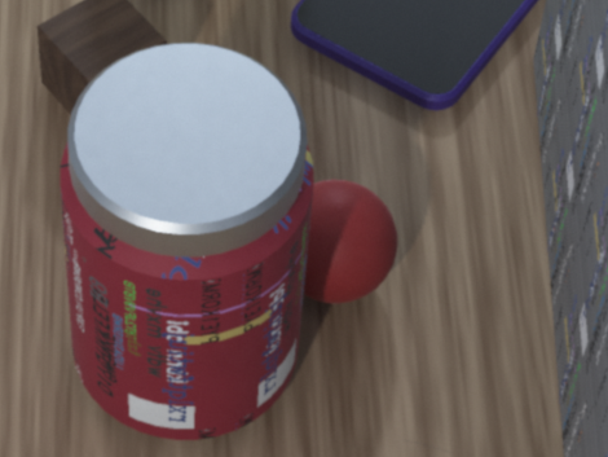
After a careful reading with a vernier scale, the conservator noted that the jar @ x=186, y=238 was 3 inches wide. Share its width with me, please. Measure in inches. 3
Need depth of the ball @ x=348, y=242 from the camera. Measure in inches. 28
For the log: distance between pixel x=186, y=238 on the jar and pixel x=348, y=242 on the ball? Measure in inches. 5
